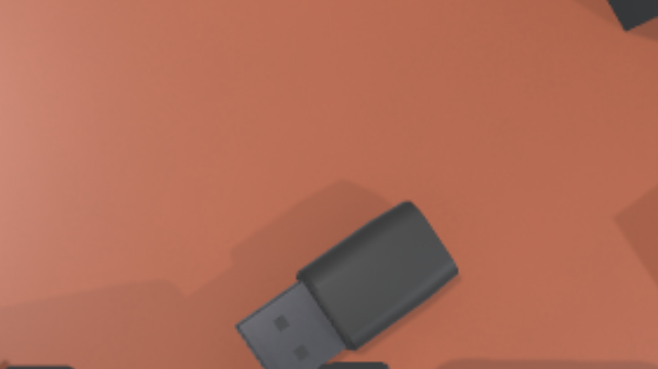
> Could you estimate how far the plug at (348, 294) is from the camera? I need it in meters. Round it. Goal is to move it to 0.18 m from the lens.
Around 0.17 m.
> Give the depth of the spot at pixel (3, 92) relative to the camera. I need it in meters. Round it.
0.18 m, roughly.
